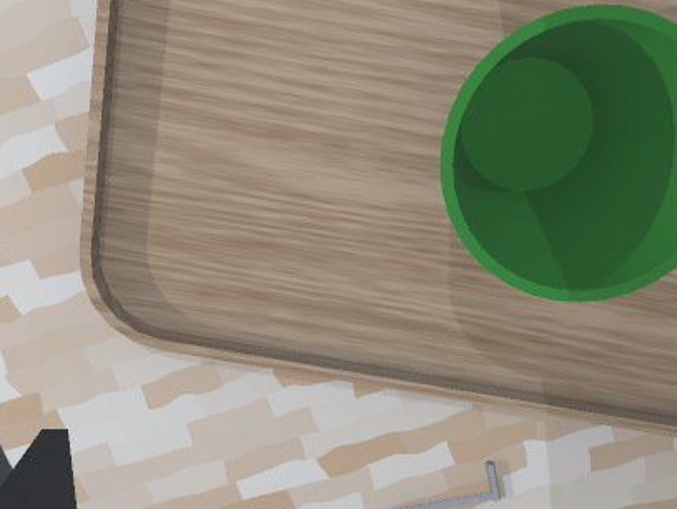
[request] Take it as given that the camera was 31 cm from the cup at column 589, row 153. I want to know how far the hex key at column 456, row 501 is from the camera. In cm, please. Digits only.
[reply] 36.2
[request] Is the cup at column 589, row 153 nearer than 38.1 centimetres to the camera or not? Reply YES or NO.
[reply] YES
